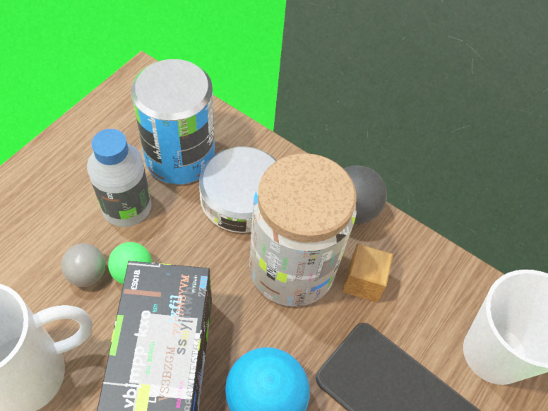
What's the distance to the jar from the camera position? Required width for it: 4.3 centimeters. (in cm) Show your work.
Real span: about 7.5 cm
Opposite edges: (253, 214), (345, 245)
Span in pixels = sqrt((345 - 253)^2 + (245 - 214)^2) = 97 px
Focal length: about 600 px
Depth = focal length * real span / span in pixels = 600 * 7.5 / 97 = 46.4 cm
